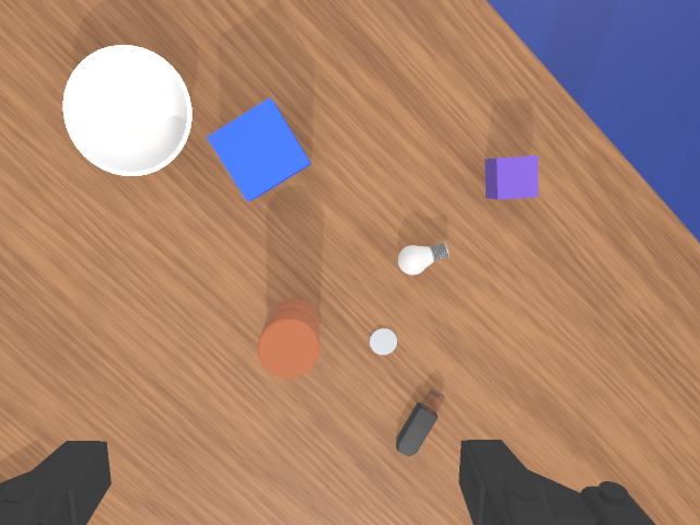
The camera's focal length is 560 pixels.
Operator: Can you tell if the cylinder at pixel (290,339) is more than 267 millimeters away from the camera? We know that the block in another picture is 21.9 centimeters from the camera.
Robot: yes
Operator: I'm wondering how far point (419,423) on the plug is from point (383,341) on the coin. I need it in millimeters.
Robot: Around 68 millimeters.
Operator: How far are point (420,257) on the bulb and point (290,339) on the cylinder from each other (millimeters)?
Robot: Somewhere around 108 millimeters.
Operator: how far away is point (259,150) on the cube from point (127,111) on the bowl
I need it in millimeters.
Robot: I'd say 108 millimeters.
